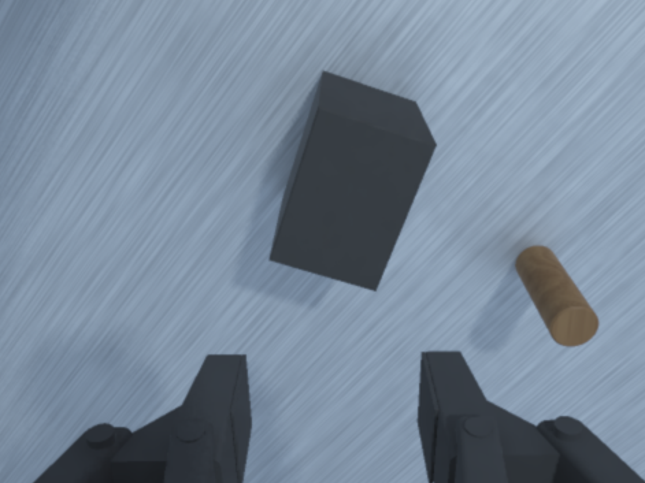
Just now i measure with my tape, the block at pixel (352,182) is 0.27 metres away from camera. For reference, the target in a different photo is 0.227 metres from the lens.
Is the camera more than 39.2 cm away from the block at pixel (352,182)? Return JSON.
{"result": false}
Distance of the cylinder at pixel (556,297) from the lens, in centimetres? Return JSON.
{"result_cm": 31.9}
